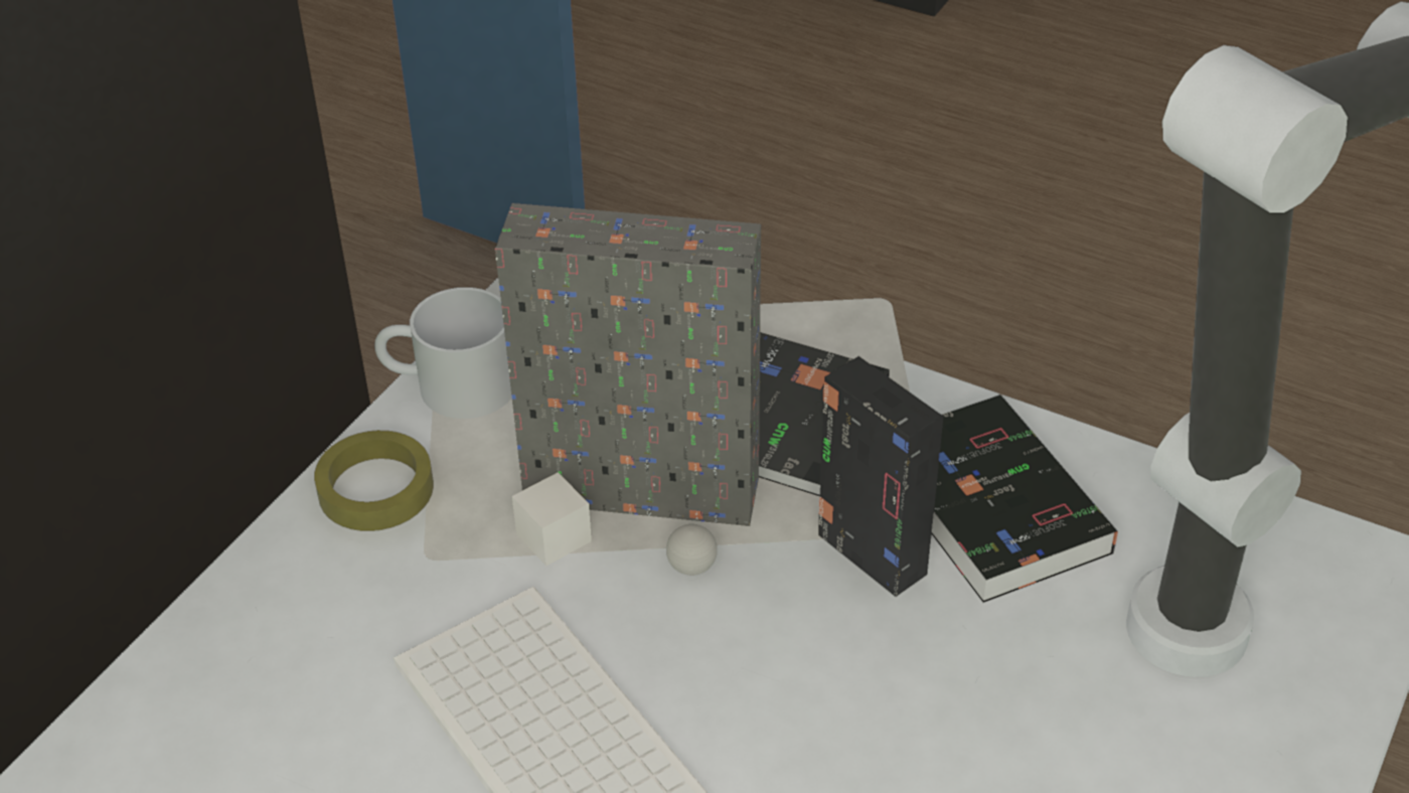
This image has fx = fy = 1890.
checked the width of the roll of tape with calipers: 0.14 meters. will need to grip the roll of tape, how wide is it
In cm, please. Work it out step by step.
True size = 14.0 cm (your figure)
Answer: 14.0 cm
